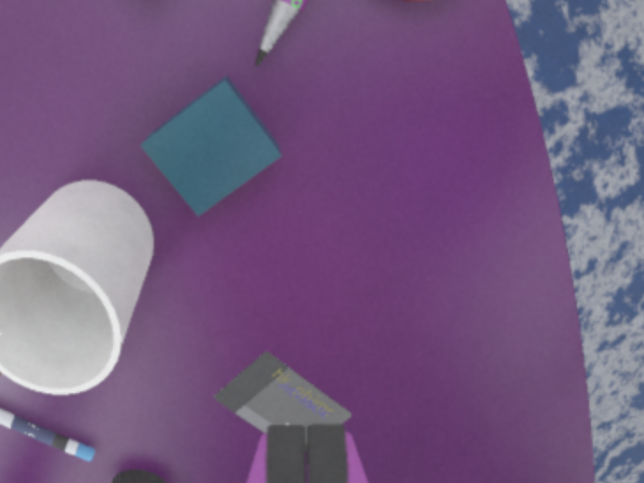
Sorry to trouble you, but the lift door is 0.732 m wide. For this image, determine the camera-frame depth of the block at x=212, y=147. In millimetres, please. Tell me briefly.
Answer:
Somewhere near 273 mm.
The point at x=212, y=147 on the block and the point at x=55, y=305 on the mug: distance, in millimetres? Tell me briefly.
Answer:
Straight line: 131 mm.
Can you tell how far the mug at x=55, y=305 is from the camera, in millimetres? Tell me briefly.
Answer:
Depth: 290 mm.
